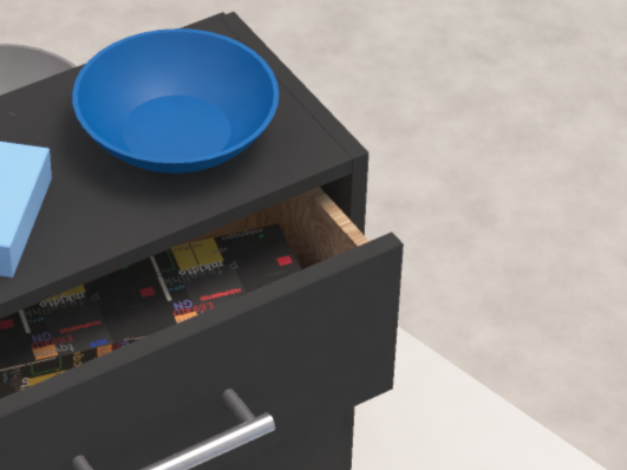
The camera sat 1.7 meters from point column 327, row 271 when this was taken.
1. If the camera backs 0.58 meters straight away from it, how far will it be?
2.28 meters
